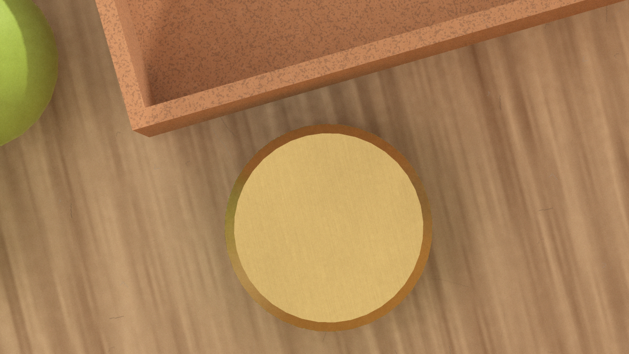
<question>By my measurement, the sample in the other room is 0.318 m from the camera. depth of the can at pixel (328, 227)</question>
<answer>0.769 m.</answer>
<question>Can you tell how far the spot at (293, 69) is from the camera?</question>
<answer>0.73 m.</answer>
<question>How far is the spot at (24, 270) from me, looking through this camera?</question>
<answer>0.803 m.</answer>
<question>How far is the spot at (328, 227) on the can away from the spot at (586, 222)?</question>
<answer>0.116 m.</answer>
